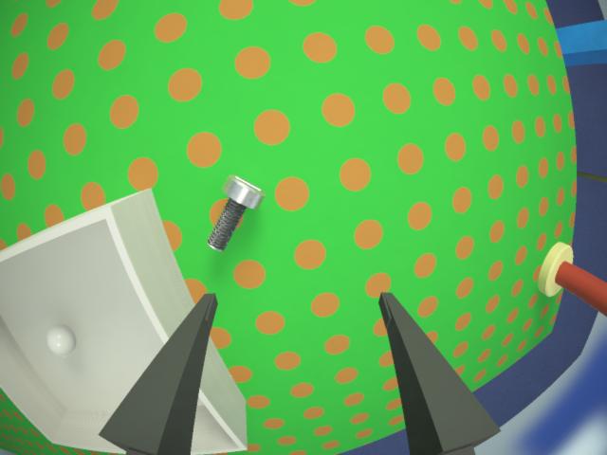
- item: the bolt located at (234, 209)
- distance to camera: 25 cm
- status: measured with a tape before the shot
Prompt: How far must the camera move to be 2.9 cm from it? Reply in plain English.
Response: That would be 22.1 cm.

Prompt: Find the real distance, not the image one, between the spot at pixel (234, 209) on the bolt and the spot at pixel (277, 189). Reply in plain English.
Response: In the real scene, the spot at pixel (234, 209) on the bolt and the spot at pixel (277, 189) are separated by 5.3 cm, point to point.

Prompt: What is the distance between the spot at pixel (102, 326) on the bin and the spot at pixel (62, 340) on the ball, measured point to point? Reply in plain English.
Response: From the spot at pixel (102, 326) on the bin to the spot at pixel (62, 340) on the ball it is 6.6 cm.

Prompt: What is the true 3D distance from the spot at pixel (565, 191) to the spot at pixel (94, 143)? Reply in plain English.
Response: The direct distance between the spot at pixel (565, 191) and the spot at pixel (94, 143) works out to 76.3 cm.

